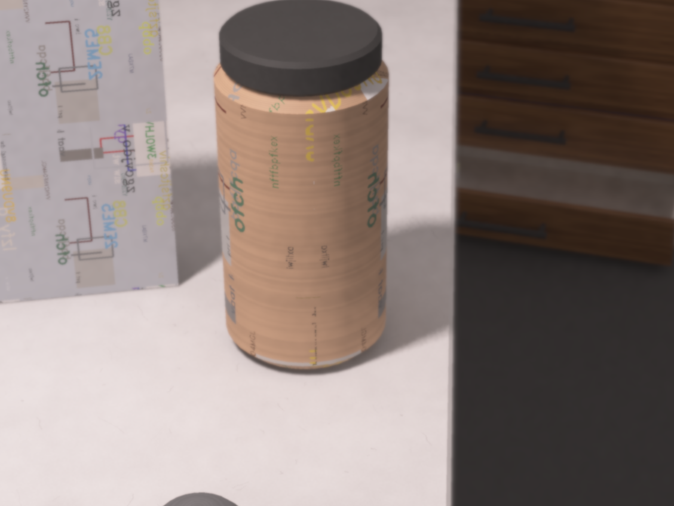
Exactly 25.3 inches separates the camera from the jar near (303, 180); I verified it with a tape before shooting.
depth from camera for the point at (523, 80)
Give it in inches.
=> approx. 95.9 inches
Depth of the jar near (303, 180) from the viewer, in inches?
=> 25.3 inches
